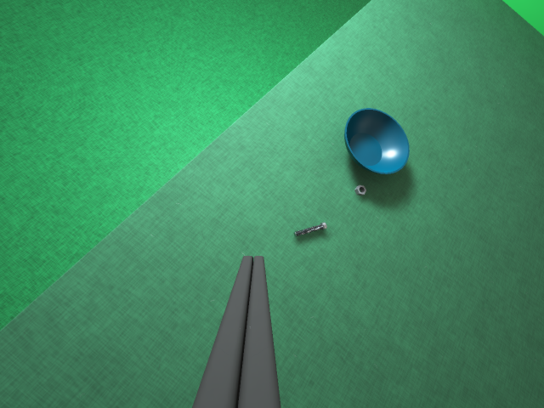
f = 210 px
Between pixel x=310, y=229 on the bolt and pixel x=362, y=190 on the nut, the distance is 12.9 centimeters.
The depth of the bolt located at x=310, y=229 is 32.6 centimeters.
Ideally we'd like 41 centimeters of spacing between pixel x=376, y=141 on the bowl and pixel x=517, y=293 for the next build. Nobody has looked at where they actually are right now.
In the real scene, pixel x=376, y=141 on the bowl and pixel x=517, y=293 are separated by 39.3 centimeters, point to point.
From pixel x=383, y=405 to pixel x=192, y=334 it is 28.7 centimeters.
